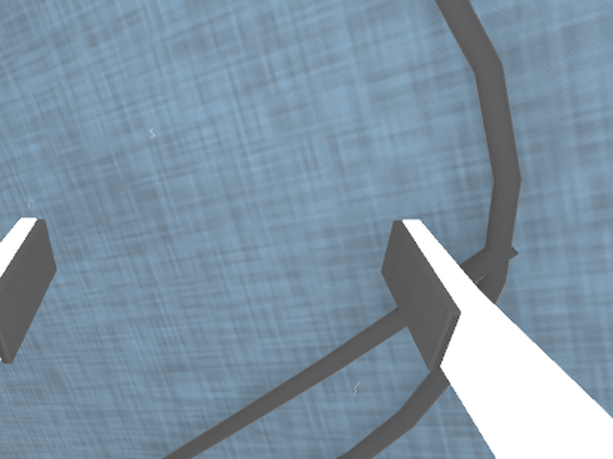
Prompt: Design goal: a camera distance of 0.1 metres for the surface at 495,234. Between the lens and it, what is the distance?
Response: 0.117 metres

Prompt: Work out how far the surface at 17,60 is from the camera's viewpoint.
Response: 0.117 metres

